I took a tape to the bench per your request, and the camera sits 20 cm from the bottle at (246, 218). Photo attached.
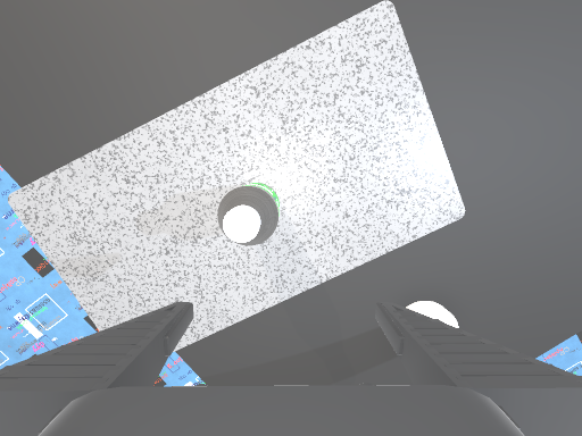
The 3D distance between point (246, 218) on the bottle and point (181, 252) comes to 19 cm.
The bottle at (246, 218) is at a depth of 20 cm.
